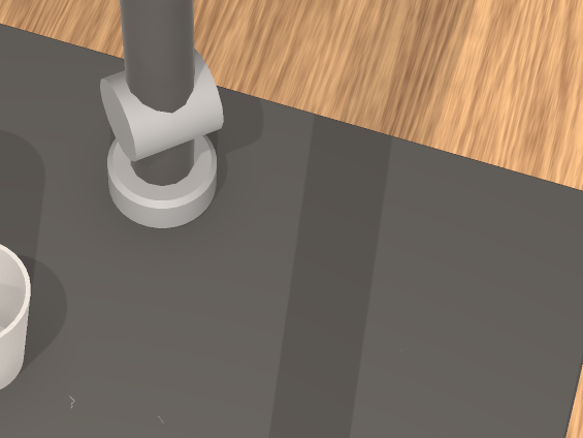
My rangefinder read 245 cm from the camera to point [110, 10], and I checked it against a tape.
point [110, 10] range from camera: 245 cm
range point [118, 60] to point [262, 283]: 23.3 cm
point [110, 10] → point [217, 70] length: 19 cm
